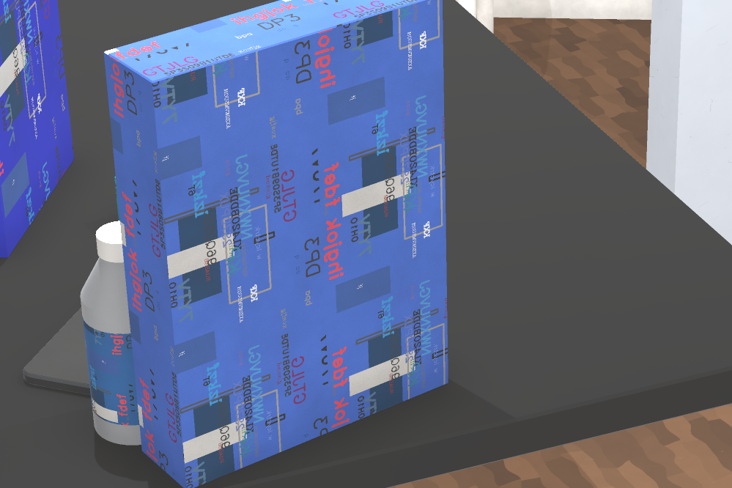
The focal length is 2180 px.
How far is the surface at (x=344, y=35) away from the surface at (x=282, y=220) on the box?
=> The direct distance between the surface at (x=282, y=220) on the box and the surface at (x=344, y=35) works out to 0.12 m.
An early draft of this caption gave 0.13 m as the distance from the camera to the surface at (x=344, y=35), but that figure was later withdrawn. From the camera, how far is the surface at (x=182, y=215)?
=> Along the camera's viewing axis, the surface at (x=182, y=215) is 1.24 m out.
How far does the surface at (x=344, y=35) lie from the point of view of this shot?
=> The surface at (x=344, y=35) is at a depth of 1.26 m.
